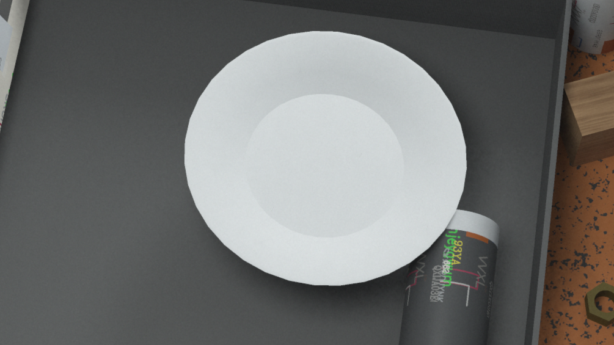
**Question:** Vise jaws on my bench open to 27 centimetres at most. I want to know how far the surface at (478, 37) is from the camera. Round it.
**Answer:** 141 centimetres or so.

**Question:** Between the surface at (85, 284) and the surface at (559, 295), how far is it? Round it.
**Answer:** 34 centimetres or so.

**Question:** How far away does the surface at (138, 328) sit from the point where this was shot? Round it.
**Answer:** About 132 centimetres from the camera.

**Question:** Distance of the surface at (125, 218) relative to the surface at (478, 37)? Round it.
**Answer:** I'd say 30 centimetres.

